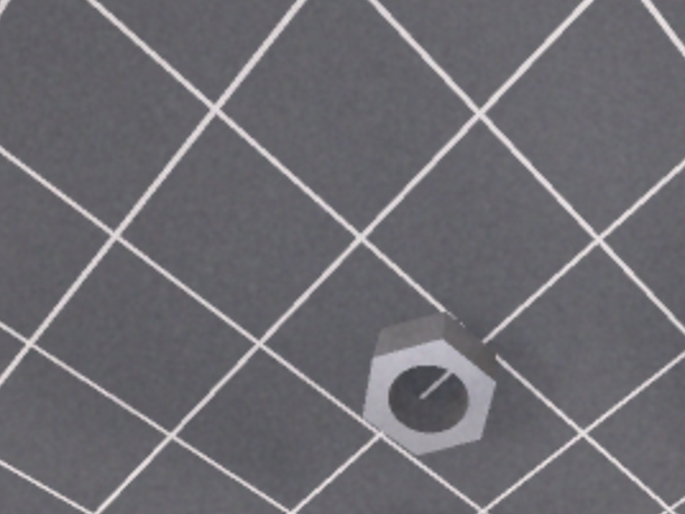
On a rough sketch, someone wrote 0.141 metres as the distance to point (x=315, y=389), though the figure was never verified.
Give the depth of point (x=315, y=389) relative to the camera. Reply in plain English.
In camera coordinates, point (x=315, y=389) has a depth of 0.166 metres.
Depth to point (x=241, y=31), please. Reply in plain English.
The distance between the lens and point (x=241, y=31) is 0.141 metres.
